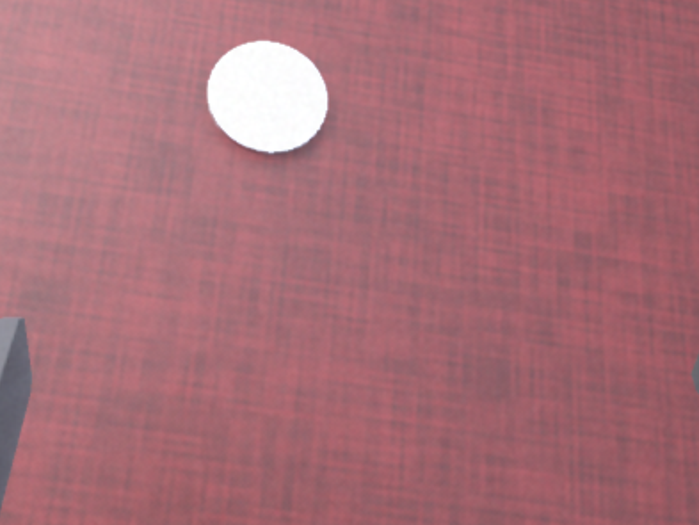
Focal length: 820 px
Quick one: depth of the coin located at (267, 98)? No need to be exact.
~16cm
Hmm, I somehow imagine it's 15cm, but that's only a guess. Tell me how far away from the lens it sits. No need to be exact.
~16cm
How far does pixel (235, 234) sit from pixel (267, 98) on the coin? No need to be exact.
~3cm
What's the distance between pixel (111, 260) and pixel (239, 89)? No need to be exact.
~4cm
